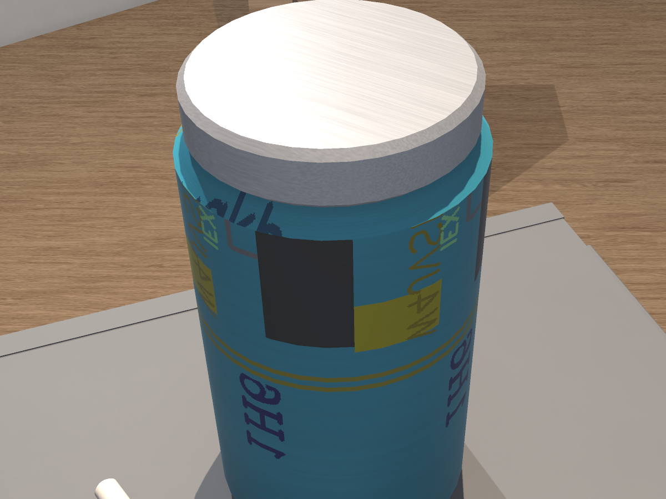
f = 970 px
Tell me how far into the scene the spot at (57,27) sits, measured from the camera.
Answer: roughly 334.2 cm
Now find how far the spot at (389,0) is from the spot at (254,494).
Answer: roughly 331.9 cm
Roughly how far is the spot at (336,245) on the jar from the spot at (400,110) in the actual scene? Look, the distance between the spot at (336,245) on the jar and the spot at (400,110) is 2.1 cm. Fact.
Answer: 2.1 cm
